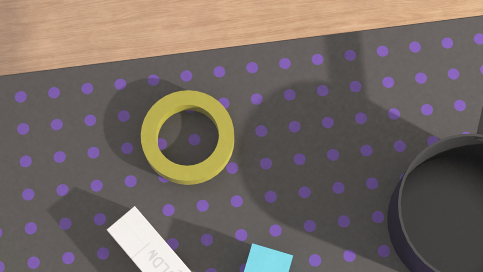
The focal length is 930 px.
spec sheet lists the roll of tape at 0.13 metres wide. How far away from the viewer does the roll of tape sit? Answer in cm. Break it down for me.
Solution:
Actual size = 13.0 cm (your figure)
Edge pixels: (141, 137), (234, 137)
Size in the image = 234 - 141 = 93 px
Depth = focal length · actual size / size in the image = 930 · 13.0 / 93 = 130.0 cm
